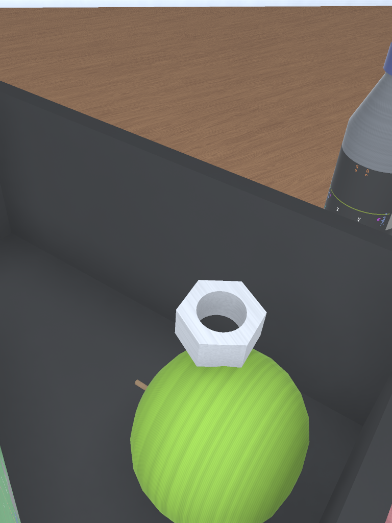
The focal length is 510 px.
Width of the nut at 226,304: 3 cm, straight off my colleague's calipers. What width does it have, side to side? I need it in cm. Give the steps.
Real span ≈ 3.0 cm (as stated)
So the width is 3.0 cm.
